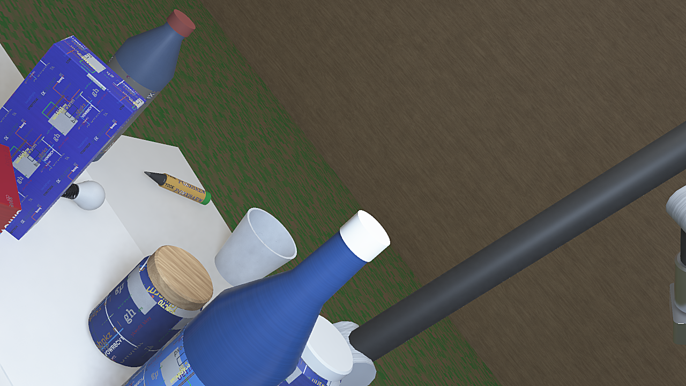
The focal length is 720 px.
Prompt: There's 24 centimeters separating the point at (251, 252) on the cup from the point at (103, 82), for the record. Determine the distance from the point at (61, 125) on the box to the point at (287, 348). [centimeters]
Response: 22.5

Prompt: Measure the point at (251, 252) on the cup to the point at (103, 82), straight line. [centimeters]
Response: 24

